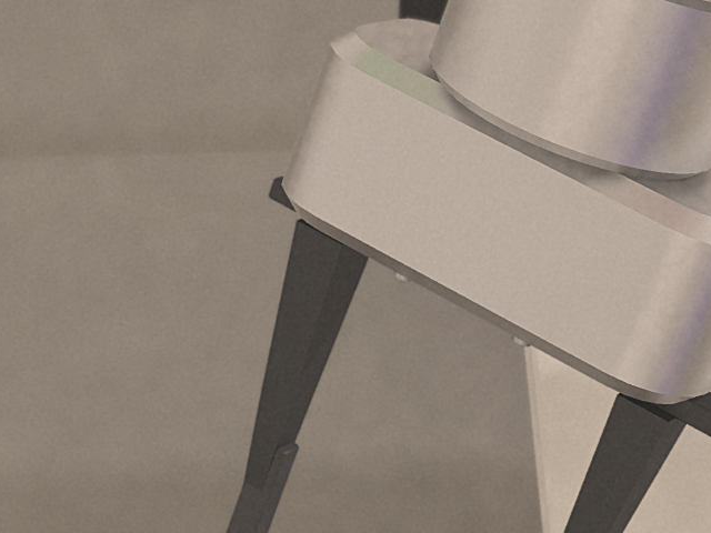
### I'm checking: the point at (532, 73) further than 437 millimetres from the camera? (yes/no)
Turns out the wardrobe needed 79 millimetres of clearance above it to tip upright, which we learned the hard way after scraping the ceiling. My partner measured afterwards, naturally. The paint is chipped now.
yes

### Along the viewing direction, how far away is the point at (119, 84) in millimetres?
2130 millimetres

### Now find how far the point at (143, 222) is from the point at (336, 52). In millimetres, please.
1455 millimetres

